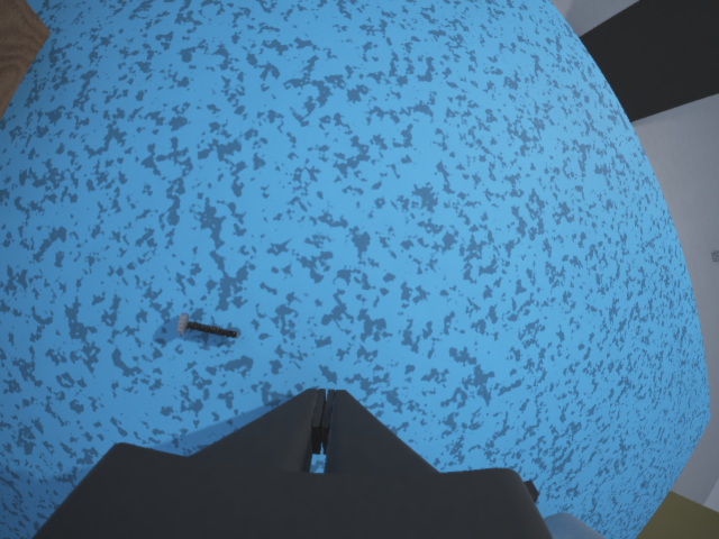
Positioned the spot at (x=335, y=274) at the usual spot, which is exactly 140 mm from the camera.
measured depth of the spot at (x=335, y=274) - 140 mm.
